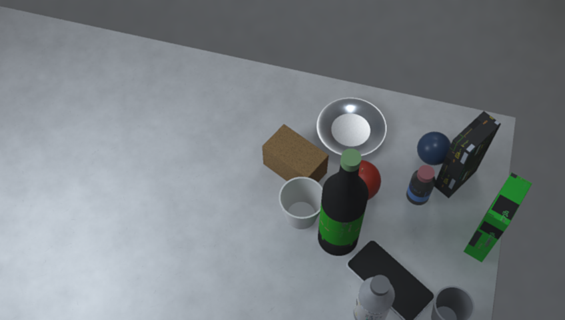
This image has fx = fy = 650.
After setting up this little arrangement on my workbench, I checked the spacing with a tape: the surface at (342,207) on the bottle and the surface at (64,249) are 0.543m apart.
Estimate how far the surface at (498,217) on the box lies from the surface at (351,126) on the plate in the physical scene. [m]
0.387m
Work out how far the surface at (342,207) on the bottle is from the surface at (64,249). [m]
0.543m
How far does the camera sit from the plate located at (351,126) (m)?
1.34m
